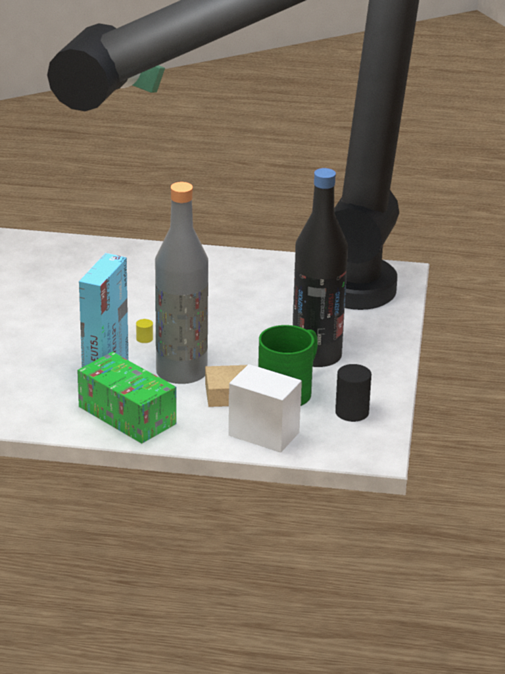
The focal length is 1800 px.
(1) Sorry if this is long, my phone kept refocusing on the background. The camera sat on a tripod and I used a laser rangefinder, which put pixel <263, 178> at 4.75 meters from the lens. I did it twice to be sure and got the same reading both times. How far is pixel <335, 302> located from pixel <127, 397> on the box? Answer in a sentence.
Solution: It comes to 0.32 meters.
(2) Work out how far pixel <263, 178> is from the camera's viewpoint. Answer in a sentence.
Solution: That's 4.75 meters.
